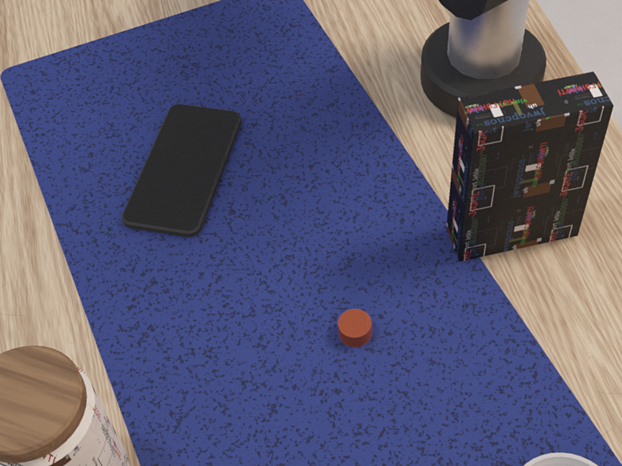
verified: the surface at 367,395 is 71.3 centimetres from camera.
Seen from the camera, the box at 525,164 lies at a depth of 69.6 centimetres.
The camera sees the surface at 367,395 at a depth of 71.3 centimetres.
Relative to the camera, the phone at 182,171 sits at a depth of 84.5 centimetres.
